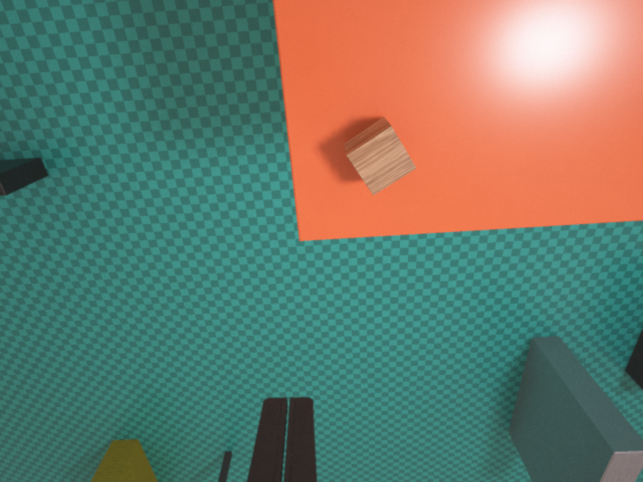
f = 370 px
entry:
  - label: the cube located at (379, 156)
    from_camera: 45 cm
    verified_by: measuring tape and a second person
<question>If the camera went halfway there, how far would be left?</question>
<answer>22.5 cm.</answer>
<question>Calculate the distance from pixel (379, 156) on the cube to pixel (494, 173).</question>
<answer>18.8 cm.</answer>
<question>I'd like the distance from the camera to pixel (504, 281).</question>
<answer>190.3 cm.</answer>
